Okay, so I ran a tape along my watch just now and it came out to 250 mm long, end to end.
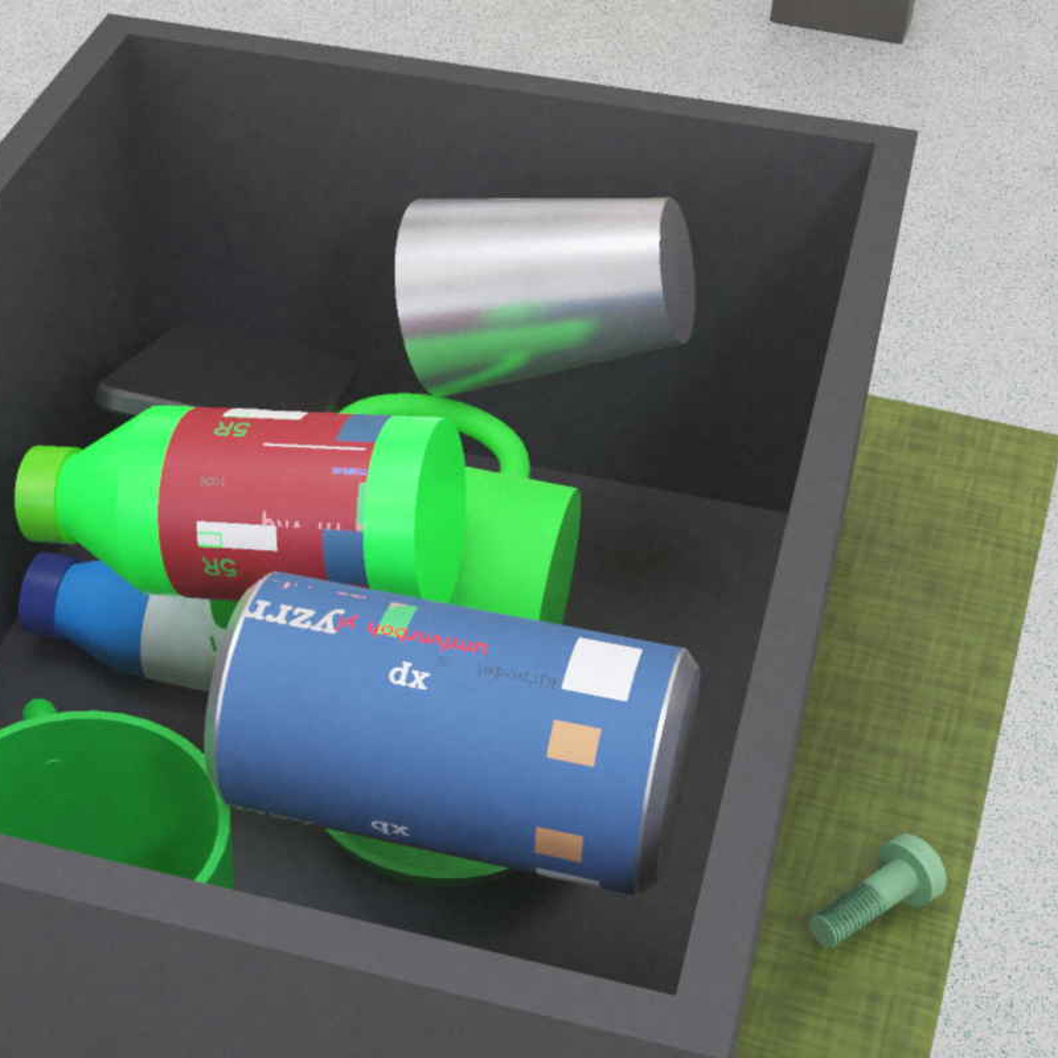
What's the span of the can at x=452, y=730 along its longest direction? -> 125 mm
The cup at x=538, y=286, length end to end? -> 100 mm
